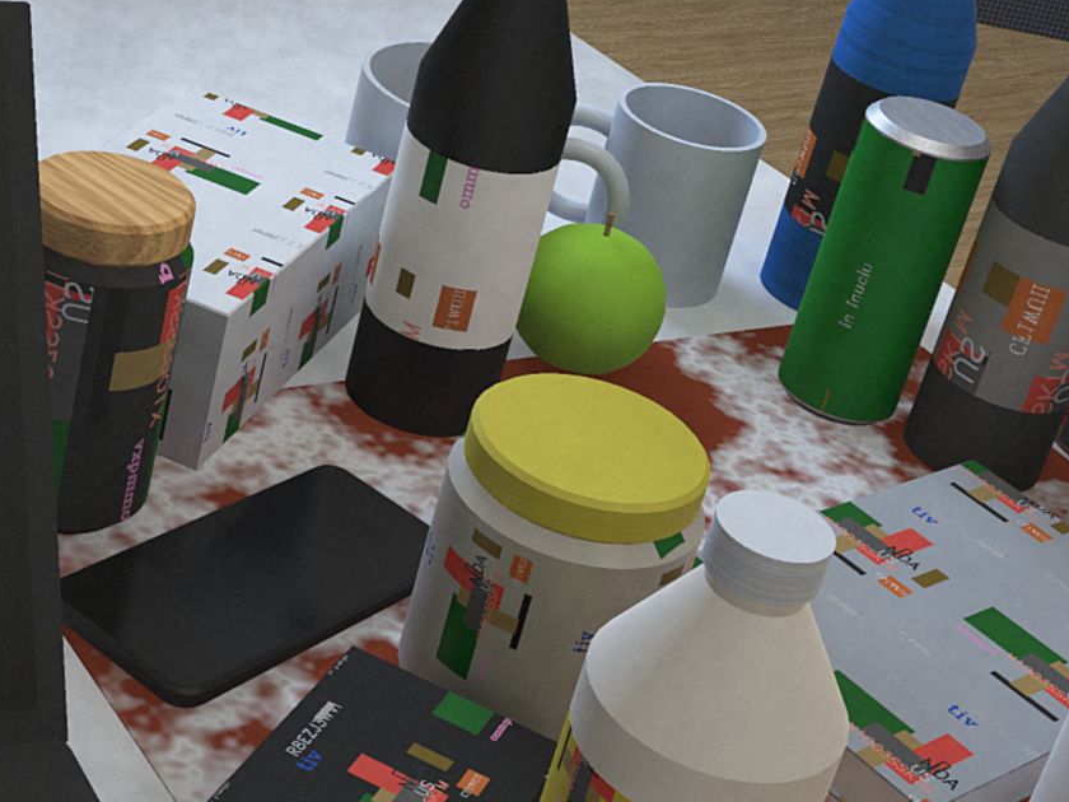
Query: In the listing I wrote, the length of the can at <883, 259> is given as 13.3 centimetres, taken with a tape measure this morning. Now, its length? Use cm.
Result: 13.3 centimeters.
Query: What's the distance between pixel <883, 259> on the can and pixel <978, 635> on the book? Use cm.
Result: 17.1 centimeters.
